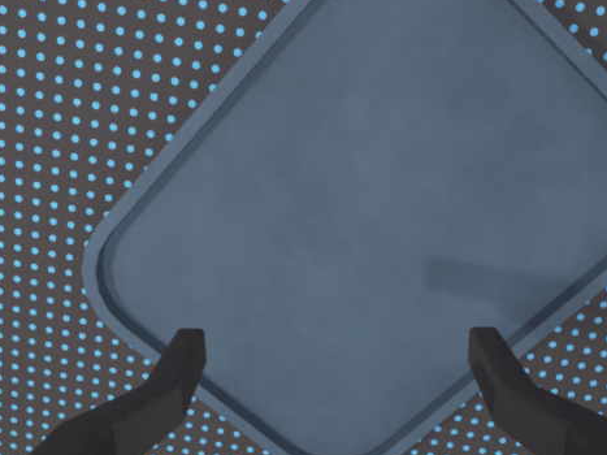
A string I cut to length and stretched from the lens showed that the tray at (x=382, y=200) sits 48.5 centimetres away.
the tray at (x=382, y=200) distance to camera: 48.5 centimetres
